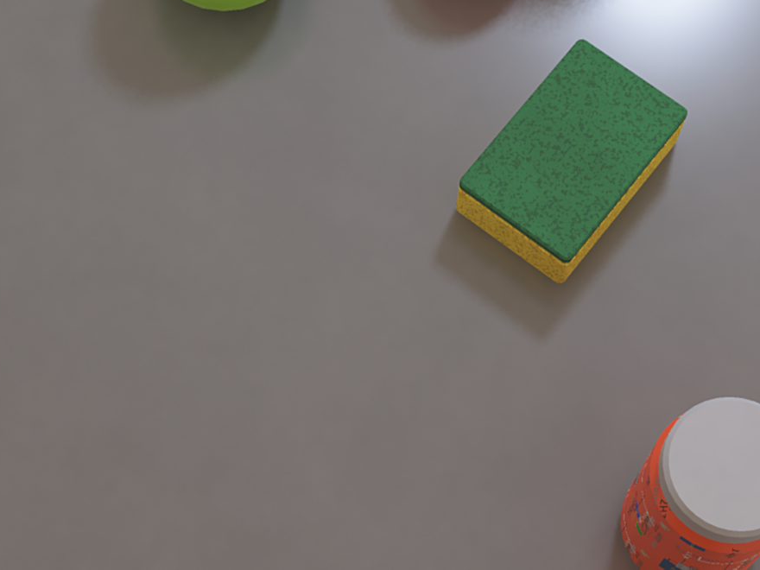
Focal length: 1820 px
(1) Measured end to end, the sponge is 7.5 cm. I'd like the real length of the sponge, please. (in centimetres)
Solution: 7.5 cm
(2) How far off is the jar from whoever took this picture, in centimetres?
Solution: 52 cm
